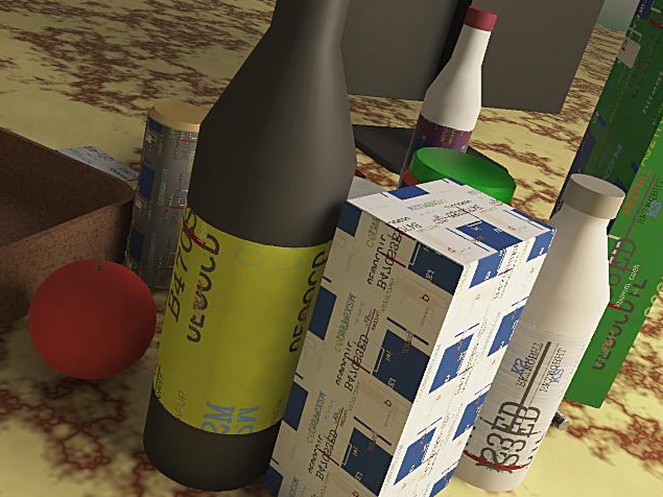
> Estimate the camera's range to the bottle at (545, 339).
40.3 cm
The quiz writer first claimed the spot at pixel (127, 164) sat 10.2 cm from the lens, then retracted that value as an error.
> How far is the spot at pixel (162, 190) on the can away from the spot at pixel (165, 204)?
1 cm
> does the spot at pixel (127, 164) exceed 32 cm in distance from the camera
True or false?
true
